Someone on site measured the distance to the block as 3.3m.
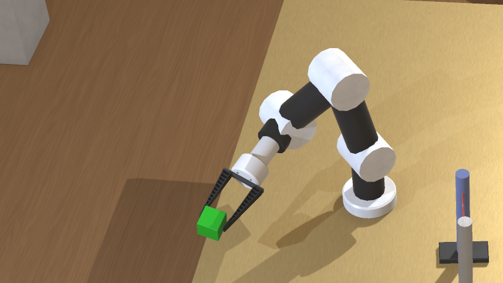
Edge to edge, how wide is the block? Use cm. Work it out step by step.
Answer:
Distance from the camera ≈ 330.0 cm (given)
Endpoints: (199, 218), (222, 227)
Span in pixels = sqrt((222 - 199)^2 + (227 - 218)^2) = 25 px
Focal length ≈ 1530 px
Actual span = distance from the camera * span in pixels / focal length = 330.0 * 25 / 1530 = 5.4 cm
